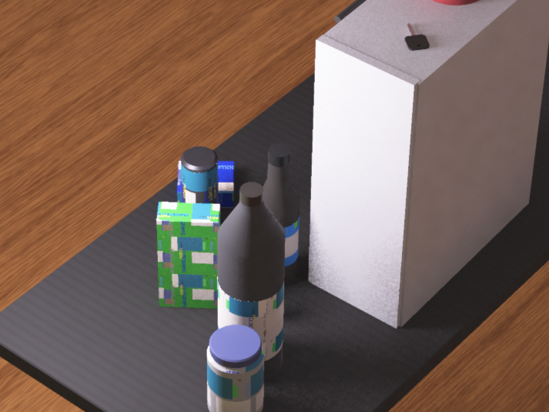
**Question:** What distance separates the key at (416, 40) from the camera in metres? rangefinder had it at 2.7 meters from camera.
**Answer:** The depth is 2.7 meters.

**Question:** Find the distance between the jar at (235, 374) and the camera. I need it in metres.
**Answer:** That's 2.71 meters.

